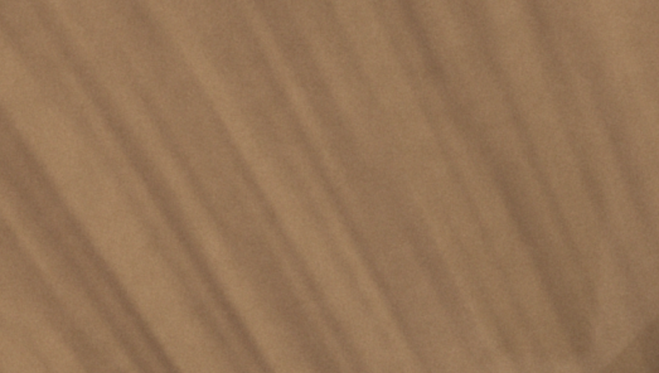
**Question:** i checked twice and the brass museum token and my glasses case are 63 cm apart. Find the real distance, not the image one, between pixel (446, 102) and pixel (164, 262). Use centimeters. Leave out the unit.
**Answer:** 3.9

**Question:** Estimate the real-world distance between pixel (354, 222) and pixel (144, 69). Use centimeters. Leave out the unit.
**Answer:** 3.1

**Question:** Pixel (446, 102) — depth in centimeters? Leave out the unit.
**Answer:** 10.9

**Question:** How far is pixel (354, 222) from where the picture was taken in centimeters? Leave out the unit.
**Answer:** 11.4

